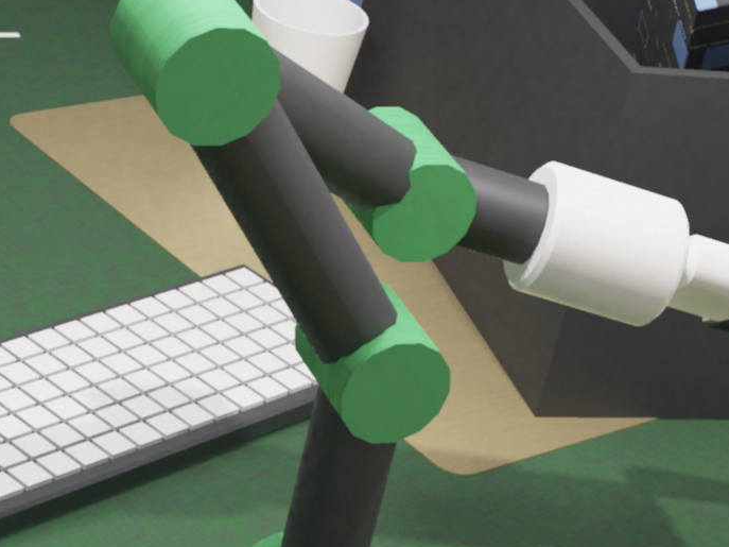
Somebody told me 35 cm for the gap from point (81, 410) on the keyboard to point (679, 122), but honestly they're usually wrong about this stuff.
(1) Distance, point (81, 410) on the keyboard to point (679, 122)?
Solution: Roughly 35.9 cm in a straight line.
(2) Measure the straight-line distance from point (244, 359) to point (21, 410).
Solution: Approximately 14.8 cm.
